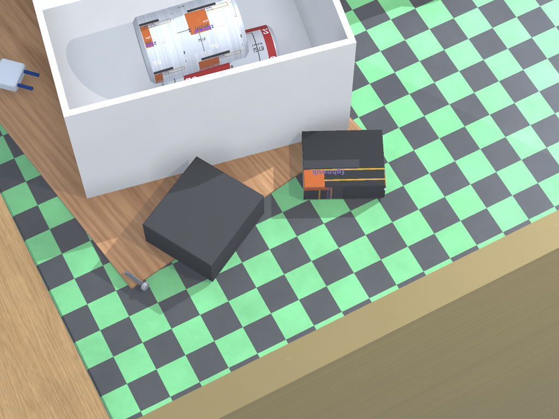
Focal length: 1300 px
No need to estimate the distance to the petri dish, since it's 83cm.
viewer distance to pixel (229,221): 136cm
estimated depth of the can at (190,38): 136cm
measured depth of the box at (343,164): 140cm
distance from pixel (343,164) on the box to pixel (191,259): 20cm
